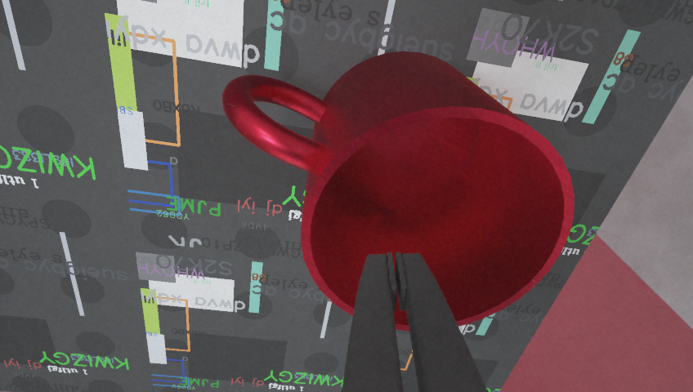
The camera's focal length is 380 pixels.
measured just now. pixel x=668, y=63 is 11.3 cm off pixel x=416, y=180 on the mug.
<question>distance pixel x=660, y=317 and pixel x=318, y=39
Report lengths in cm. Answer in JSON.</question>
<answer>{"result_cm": 183.3}</answer>
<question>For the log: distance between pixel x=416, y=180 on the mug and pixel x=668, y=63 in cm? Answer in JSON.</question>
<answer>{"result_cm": 11.3}</answer>
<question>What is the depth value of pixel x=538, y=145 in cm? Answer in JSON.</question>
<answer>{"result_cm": 9.3}</answer>
